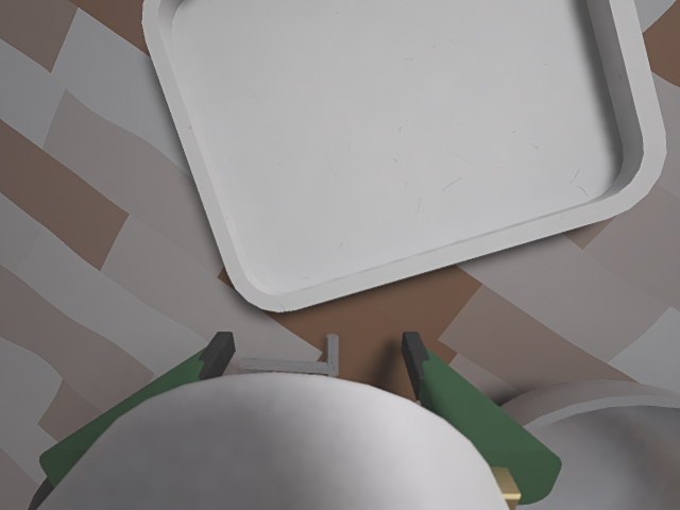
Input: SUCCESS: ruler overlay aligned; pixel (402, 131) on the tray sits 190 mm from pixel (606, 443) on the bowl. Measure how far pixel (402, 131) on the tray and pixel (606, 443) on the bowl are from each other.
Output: 190 mm
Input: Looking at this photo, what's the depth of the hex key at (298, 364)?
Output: about 149 mm
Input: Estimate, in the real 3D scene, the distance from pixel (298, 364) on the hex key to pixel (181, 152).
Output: about 138 mm
